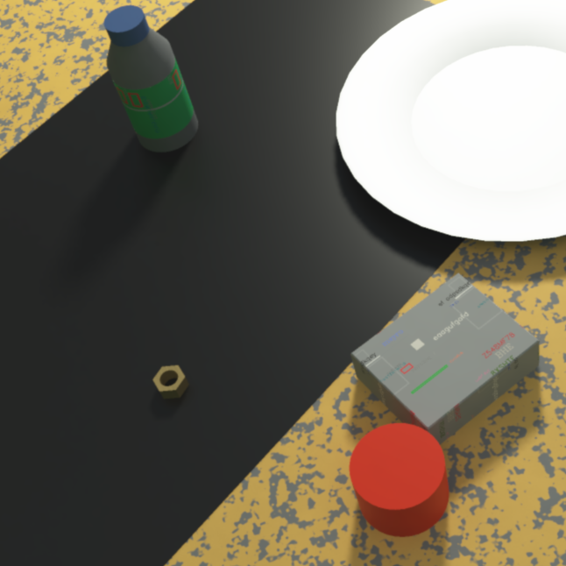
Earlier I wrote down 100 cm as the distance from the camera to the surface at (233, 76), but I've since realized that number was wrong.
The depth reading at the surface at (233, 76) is 85.7 cm.
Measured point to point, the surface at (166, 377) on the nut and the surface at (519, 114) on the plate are 33.2 cm apart.
